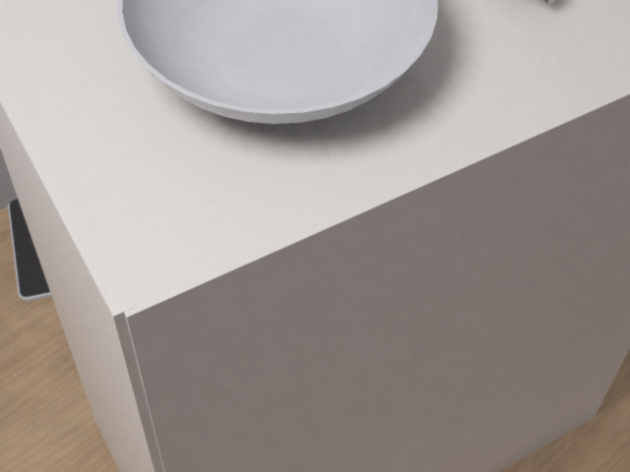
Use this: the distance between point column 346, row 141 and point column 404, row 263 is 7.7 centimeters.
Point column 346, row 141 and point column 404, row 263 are 7.7 centimeters apart.
